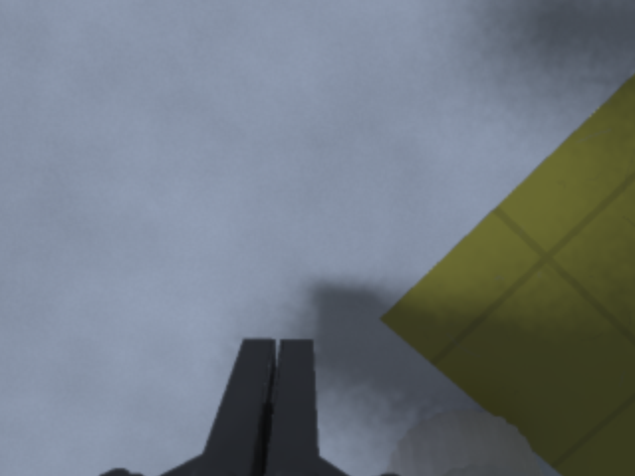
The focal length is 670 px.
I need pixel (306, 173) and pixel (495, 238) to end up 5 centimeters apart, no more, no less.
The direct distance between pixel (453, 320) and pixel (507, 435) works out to 4 centimeters.
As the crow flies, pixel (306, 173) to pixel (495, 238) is 6 centimeters.
